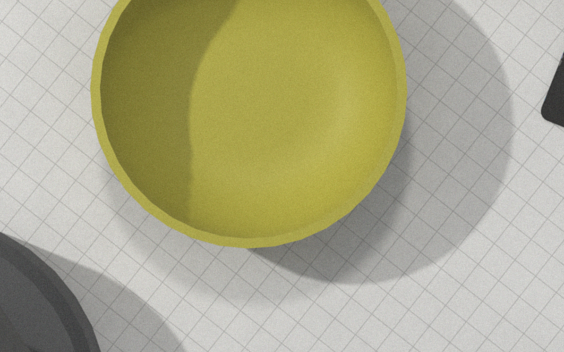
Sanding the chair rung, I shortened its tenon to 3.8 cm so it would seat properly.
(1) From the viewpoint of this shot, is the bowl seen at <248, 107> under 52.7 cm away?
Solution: nope
